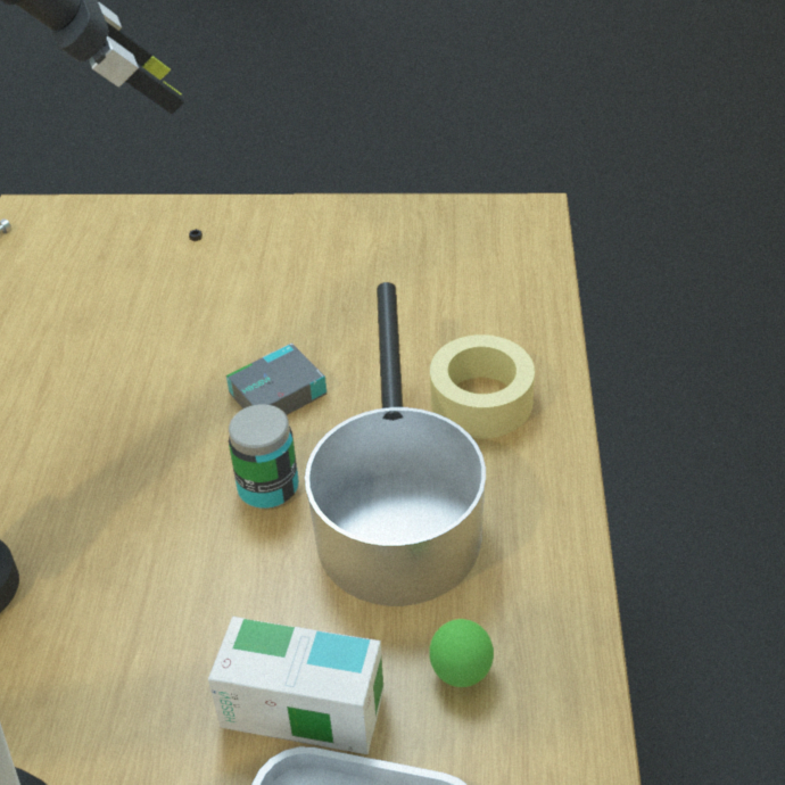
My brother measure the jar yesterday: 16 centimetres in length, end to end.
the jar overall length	16 centimetres
